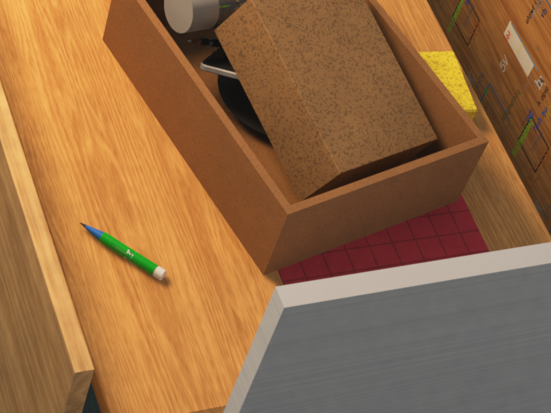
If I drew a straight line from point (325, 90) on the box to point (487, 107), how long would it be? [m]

Approximately 0.96 m

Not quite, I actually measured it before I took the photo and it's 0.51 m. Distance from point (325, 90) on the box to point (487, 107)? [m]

0.51 m

